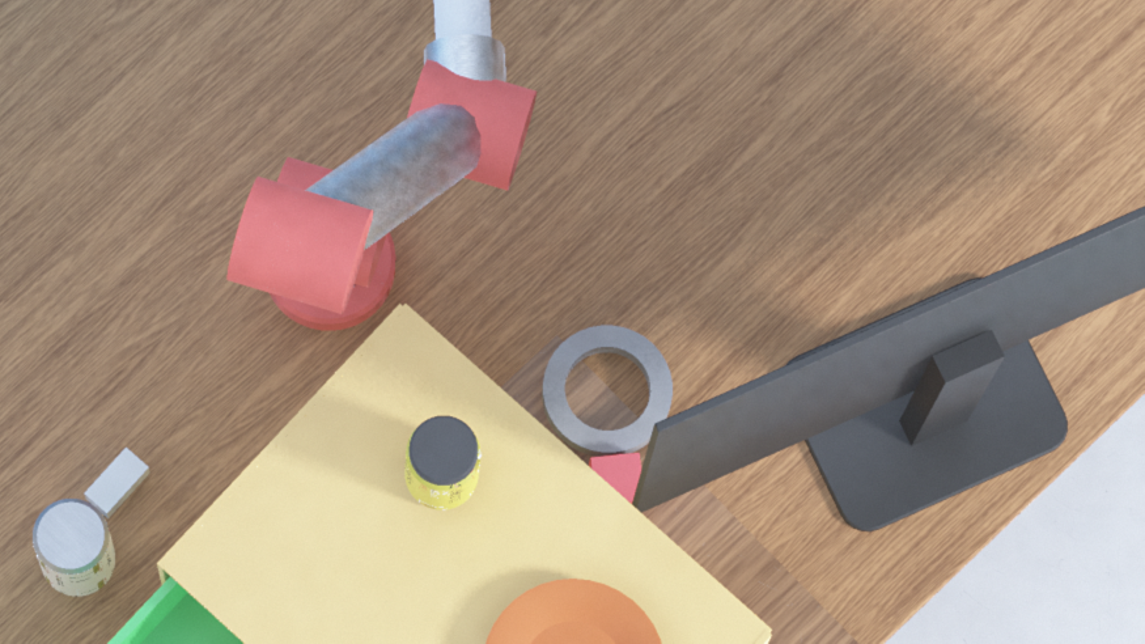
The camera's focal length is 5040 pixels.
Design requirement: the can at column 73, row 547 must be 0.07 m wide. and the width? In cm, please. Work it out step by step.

Distance ~ 432.5 cm
Opposite edges: (38, 559), (110, 535)
Size in pixels = sqrt((110 - 38)**2 + (559 - 535)**2) = 76 px
Real size = distance * size in pixels / focal length = 432.5 * 76 / 5040 = 6.5 cm
